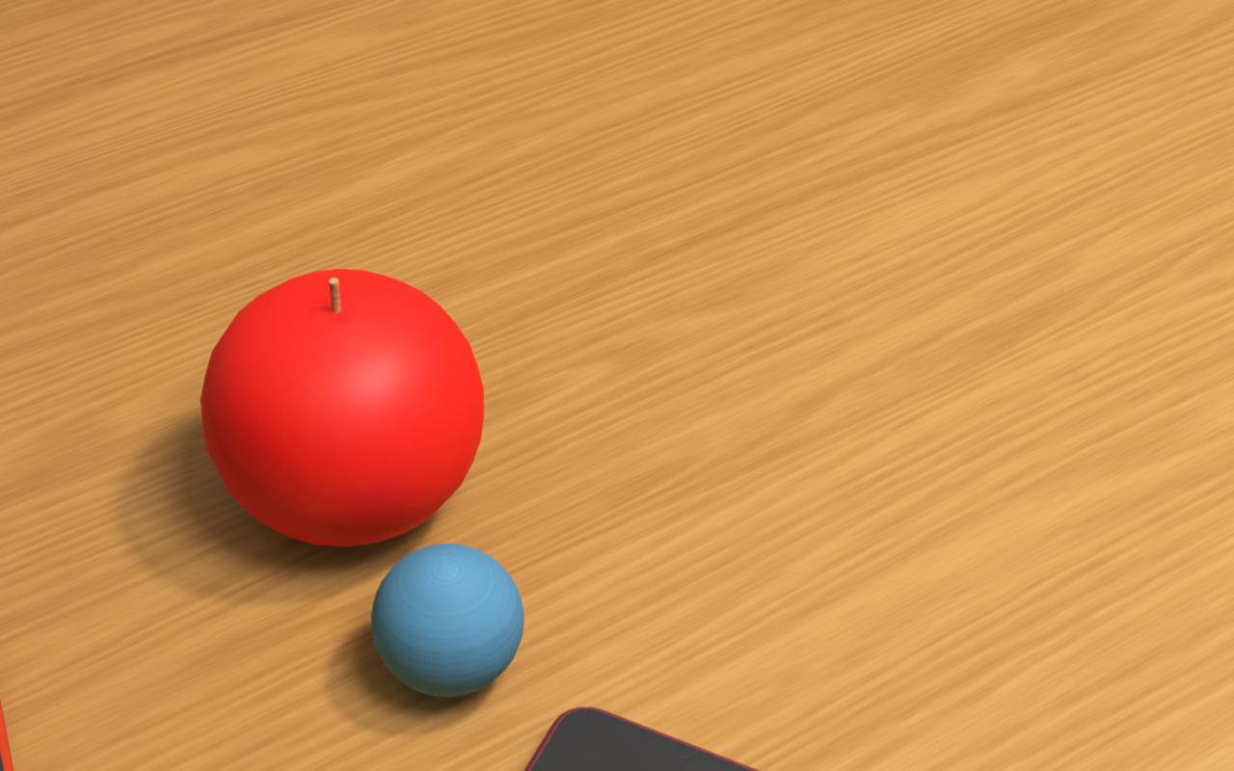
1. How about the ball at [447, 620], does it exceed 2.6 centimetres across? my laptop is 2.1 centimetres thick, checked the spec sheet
yes
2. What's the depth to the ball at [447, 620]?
53.4 centimetres
